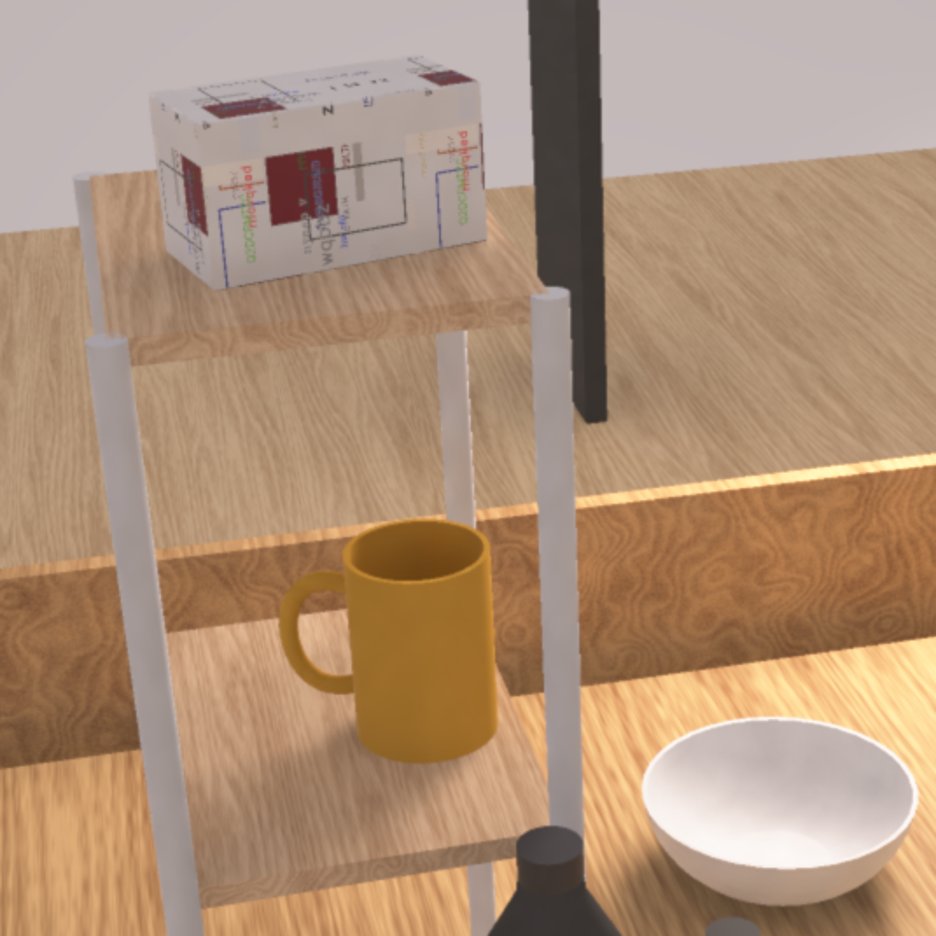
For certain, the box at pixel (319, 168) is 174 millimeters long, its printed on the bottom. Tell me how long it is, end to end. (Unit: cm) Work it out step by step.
Physical size = 17.4 cm (as stated)
There's nothing to calculate: the length is 17.4 cm.
